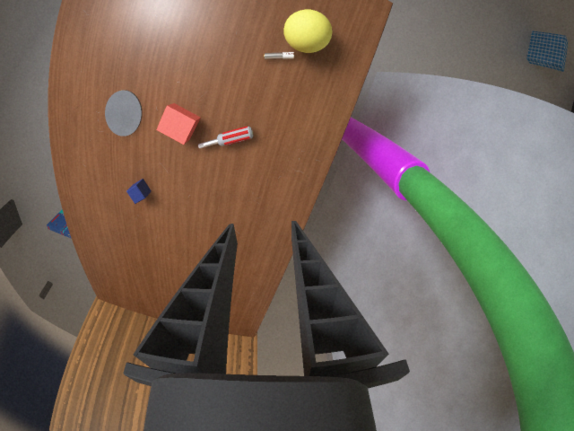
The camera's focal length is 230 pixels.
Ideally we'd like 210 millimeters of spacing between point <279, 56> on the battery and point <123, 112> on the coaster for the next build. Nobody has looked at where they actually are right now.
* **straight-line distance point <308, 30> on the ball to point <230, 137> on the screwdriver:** 196 millimeters
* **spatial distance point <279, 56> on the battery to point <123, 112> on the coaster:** 284 millimeters
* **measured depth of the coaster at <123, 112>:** 297 millimeters
